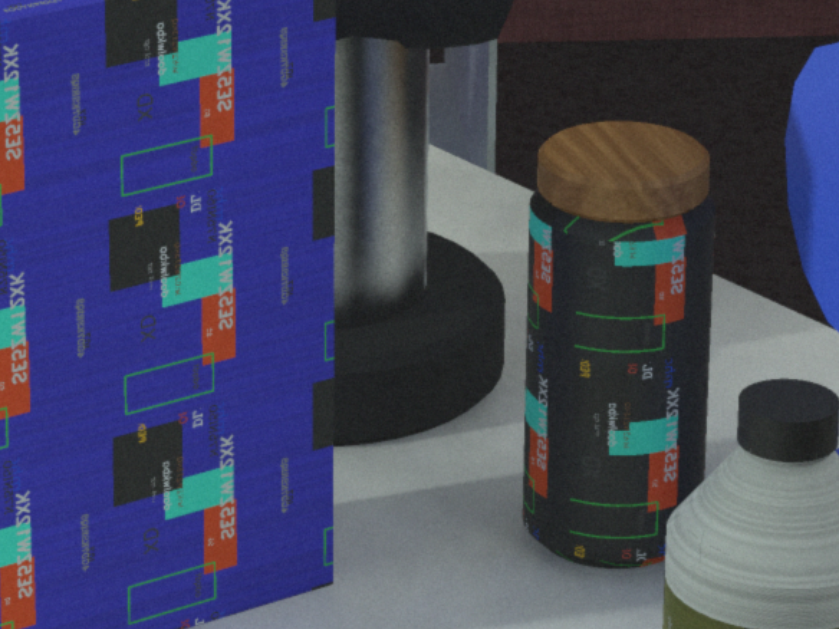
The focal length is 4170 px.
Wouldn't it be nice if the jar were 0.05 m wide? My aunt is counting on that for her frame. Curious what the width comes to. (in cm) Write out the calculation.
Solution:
Distance from the camera ~ 142.1 cm
Edge pixels: (526, 342), (708, 346)
Size in pixels = sqrt((708 - 526)**2 + (346 - 342)**2) = 182 px
Actual size = distance from the camera * size in pixels / focal length = 142.1 * 182 / 4170 = 6.2 cm
